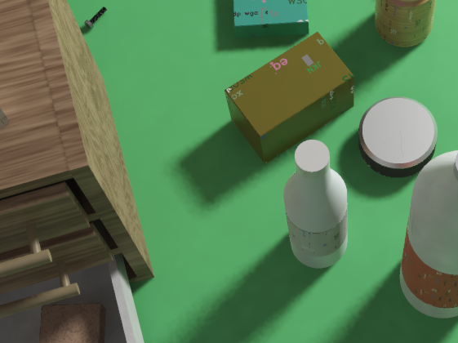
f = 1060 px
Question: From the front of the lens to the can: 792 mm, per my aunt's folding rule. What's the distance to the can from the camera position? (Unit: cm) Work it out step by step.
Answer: Depth ≈ 79.2 cm (from the question)
There's nothing to calculate: the depth is 79.2 cm.
